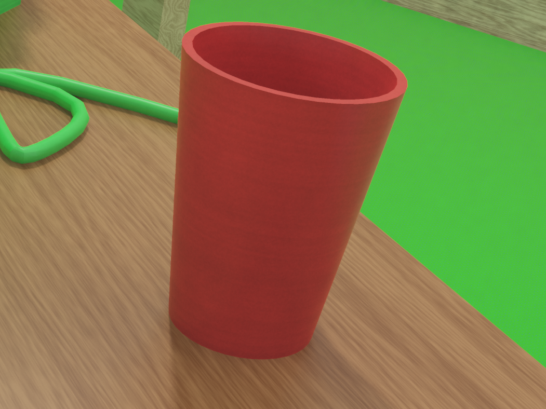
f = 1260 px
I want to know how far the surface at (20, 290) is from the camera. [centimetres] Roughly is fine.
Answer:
About 39 centimetres.
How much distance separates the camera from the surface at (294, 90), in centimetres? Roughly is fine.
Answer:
About 40 centimetres.
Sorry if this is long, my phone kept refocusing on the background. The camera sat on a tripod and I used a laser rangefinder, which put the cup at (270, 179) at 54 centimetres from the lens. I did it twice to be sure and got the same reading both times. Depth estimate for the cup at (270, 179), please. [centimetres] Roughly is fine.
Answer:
54 centimetres.
